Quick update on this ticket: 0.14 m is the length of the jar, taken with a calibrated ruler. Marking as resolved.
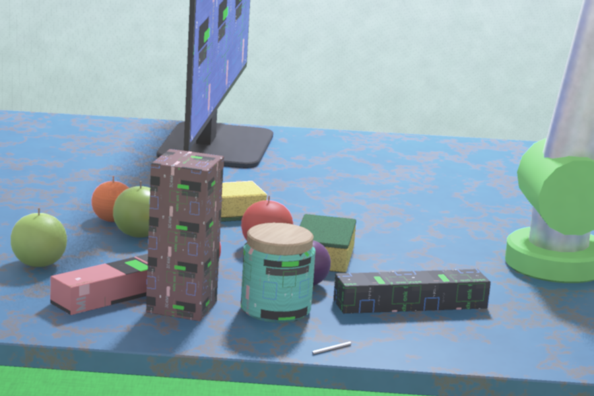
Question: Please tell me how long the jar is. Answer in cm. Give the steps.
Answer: Real size ~ 14.0 cm (from the question)
There's nothing to calculate: the length is 14.0 cm.
